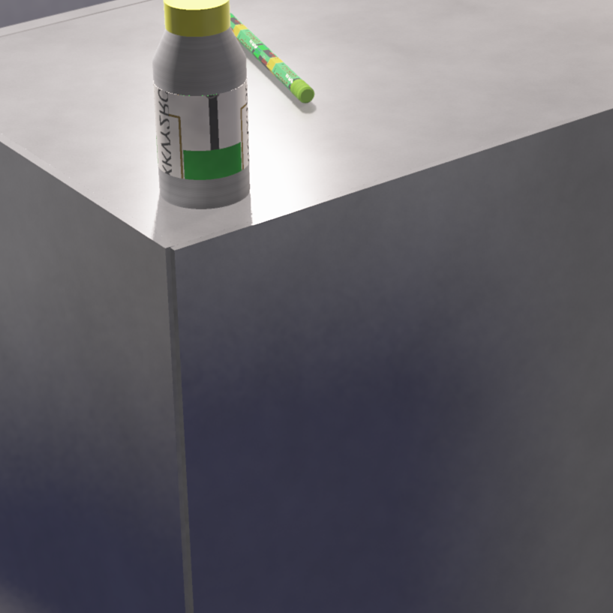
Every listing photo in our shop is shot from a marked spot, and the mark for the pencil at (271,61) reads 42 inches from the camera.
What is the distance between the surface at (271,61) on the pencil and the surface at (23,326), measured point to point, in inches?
~7.8 inches
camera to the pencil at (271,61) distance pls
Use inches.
42 inches
